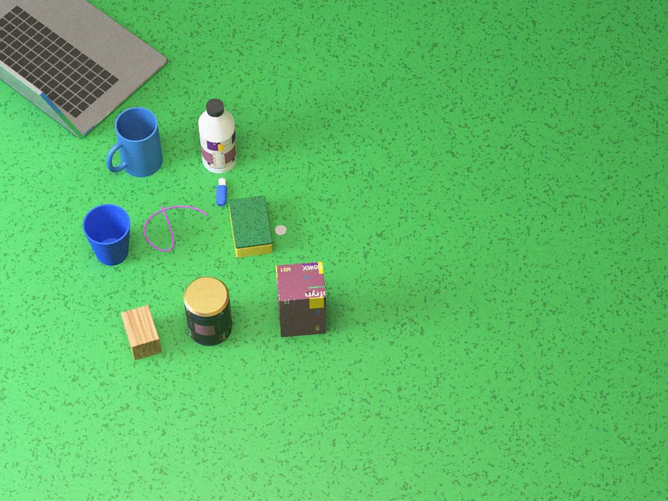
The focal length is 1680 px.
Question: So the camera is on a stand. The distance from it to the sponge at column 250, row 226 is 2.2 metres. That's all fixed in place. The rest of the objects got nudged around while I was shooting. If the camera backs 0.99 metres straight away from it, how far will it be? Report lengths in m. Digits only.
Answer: 3.19

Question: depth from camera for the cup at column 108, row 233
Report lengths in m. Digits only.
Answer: 2.21

